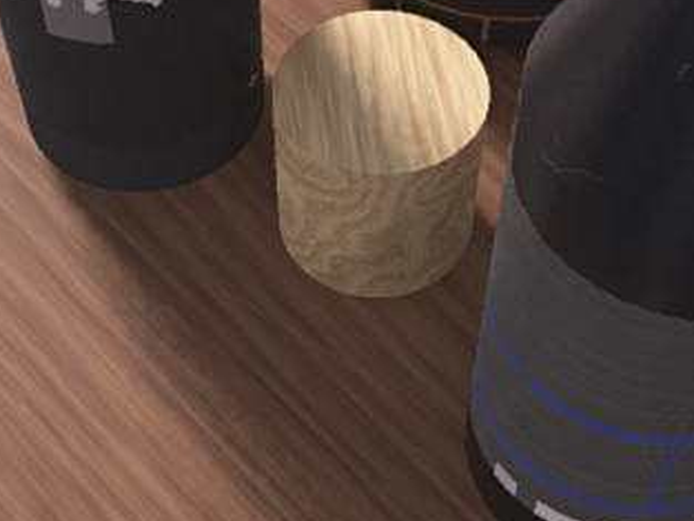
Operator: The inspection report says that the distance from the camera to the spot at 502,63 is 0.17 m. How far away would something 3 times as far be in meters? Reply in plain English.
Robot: That comes to 0.51 m.
